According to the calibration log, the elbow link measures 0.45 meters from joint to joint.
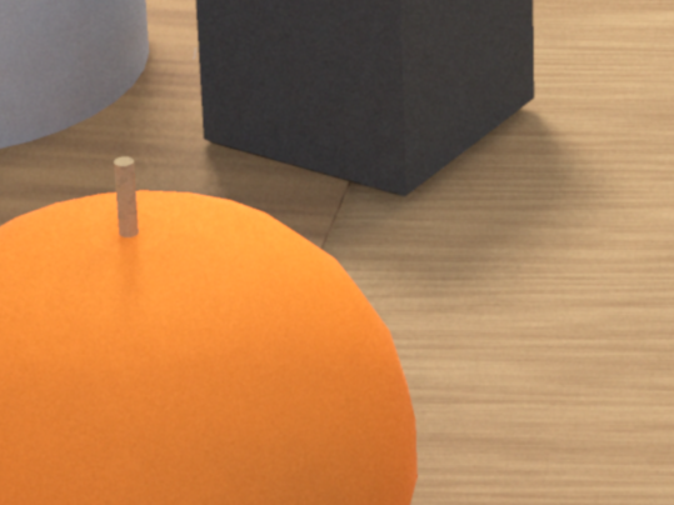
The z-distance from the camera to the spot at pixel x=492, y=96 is 0.656 meters.
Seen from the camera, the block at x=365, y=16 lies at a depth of 0.629 meters.
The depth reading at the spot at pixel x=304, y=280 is 0.498 meters.
